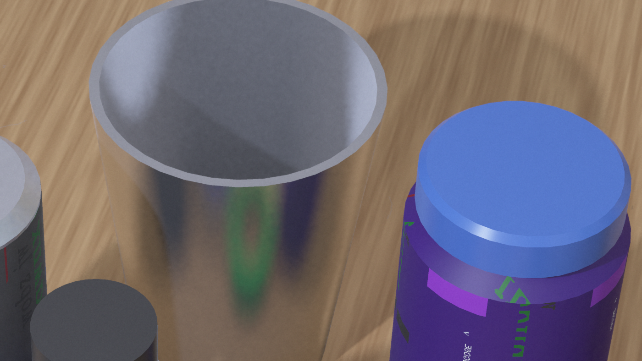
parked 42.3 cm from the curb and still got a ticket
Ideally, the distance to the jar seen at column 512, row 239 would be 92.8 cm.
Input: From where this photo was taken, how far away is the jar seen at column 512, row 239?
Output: 57.1 cm
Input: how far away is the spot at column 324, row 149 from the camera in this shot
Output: 71.1 cm
